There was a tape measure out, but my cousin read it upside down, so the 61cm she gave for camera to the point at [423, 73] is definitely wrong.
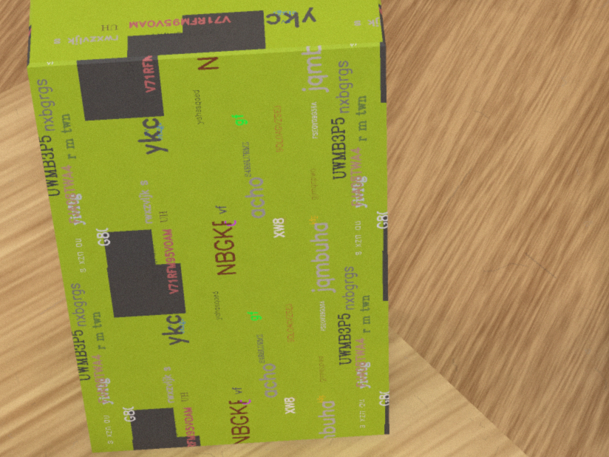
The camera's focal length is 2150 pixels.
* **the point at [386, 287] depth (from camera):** 63cm.
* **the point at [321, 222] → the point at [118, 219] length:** 6cm.
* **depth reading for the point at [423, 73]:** 80cm.
